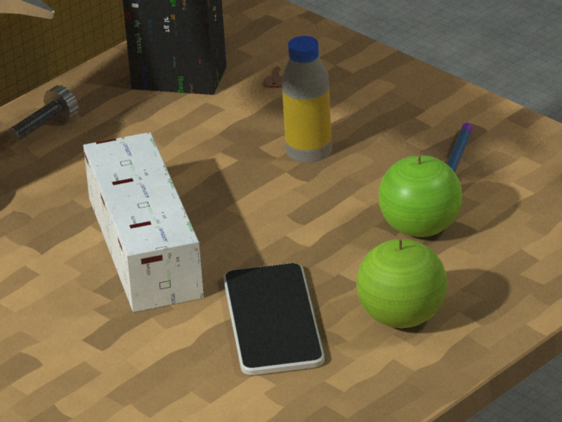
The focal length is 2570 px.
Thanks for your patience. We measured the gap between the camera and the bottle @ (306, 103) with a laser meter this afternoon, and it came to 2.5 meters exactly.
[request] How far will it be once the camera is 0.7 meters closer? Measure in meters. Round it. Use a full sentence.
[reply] That comes to 1.8 meters.
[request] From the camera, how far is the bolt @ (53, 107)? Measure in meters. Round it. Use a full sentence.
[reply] The camera depth at the bolt @ (53, 107) is 2.6 meters.
